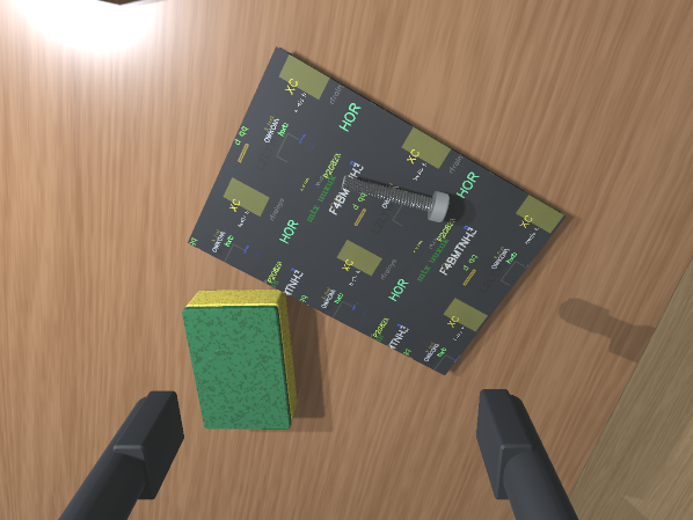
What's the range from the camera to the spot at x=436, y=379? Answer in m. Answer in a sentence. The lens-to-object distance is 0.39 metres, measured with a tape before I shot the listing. The camera sees the spot at x=436, y=379 at a depth of 0.39 metres.
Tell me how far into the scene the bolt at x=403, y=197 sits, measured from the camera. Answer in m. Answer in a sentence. The camera is separated from the bolt at x=403, y=197 by 0.31 metres.
